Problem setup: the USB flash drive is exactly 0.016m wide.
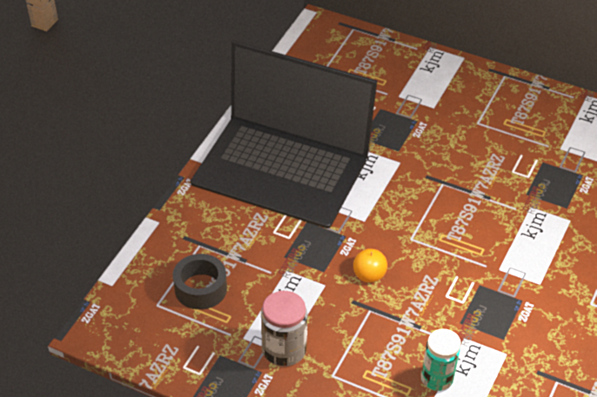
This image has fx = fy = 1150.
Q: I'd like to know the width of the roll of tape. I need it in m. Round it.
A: 0.1
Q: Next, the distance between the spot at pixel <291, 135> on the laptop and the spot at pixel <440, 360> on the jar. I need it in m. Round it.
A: 0.7
